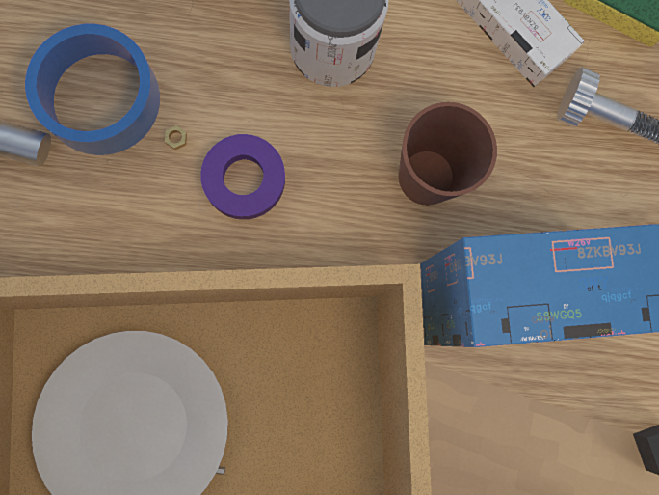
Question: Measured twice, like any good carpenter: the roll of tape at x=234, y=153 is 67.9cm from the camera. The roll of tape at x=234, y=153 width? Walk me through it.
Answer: Distance ≈ 67.9 cm (given)
Endpoints: (200, 177), (284, 177)
Apparent size = 284 − 200 = 84 px
Focal length ≈ 870 px
True size = distance × apparent size ÷ focal length = 67.9 × 84 ÷ 870 = 6.6 cm
